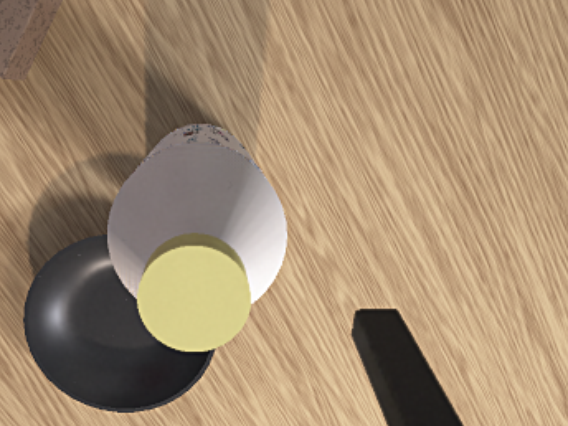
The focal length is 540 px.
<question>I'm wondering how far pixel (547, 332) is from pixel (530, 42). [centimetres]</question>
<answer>18.9</answer>
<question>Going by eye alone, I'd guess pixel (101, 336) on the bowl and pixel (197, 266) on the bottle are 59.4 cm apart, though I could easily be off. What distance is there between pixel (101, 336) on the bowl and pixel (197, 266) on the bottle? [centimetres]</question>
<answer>24.3</answer>
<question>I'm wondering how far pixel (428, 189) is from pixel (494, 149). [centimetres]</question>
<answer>4.4</answer>
